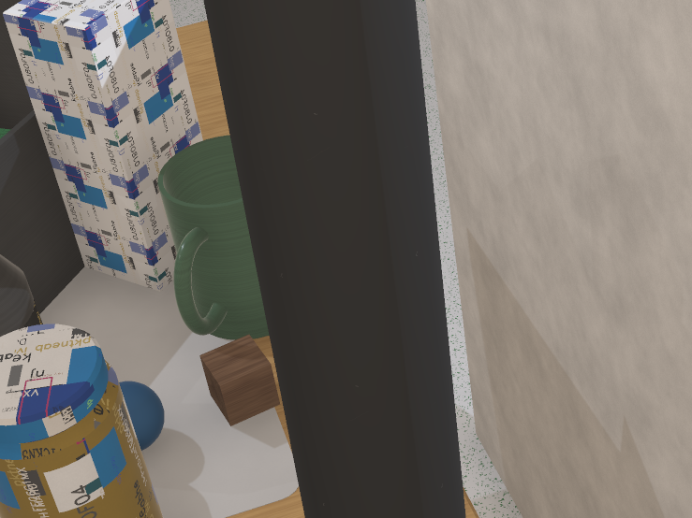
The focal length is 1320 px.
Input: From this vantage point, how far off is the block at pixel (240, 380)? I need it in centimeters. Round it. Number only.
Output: 73
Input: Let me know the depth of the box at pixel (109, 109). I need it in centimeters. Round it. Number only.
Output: 77
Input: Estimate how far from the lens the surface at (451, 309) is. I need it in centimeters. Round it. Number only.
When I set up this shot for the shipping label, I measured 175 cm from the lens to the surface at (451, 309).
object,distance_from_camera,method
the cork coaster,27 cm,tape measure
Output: 175
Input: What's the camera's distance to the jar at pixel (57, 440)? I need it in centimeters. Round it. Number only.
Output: 58
